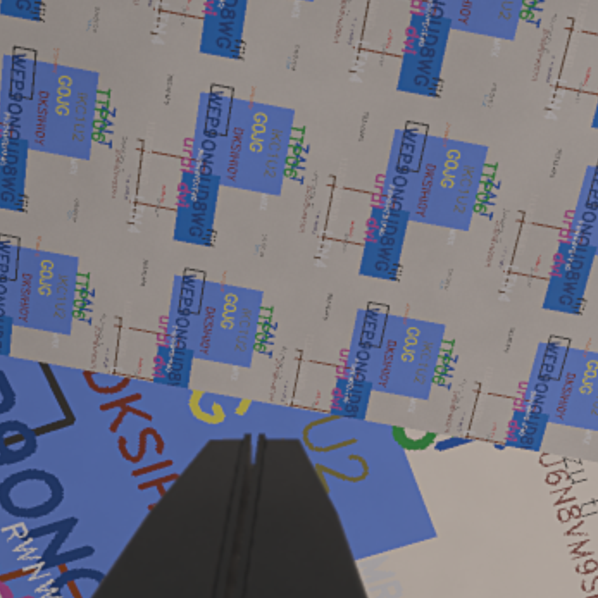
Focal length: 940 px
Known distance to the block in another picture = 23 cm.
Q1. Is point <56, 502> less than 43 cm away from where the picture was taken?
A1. yes

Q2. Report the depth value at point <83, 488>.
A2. 32.7 cm

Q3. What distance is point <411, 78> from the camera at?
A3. 26.9 cm

